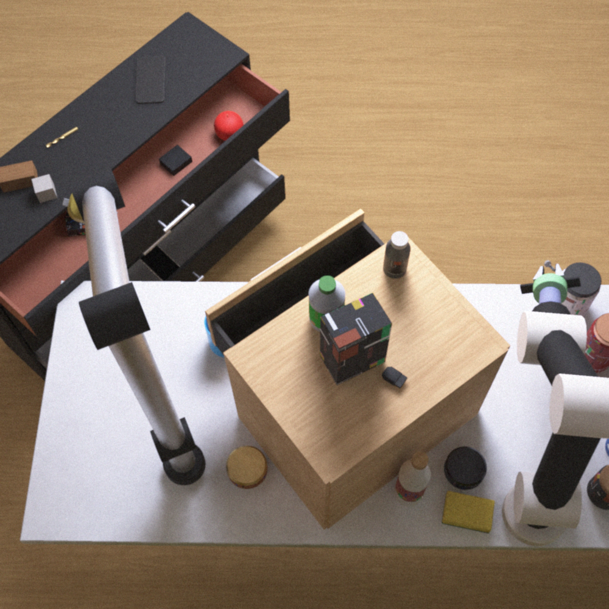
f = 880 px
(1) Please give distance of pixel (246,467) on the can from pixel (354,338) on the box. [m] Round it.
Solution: 0.5 metres
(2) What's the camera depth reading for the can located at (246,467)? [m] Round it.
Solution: 1.8 metres
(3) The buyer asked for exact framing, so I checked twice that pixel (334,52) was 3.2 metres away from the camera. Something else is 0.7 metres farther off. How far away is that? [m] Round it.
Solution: 3.9 metres
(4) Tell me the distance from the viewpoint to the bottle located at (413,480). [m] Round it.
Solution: 1.7 metres
